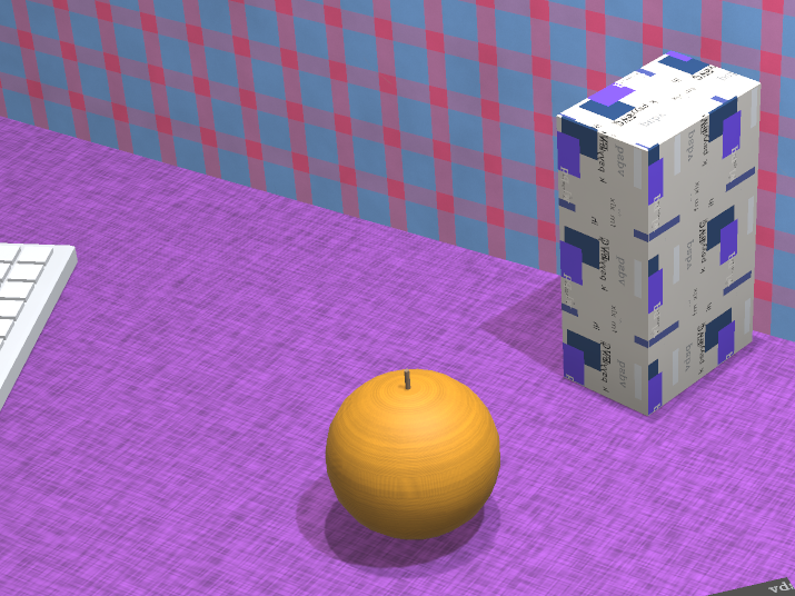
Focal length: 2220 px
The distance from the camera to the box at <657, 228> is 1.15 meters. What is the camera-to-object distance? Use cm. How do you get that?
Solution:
Distance from the camera ≈ 115.0 cm, as given
No estimate is needed, so the answer is 115.0 cm.
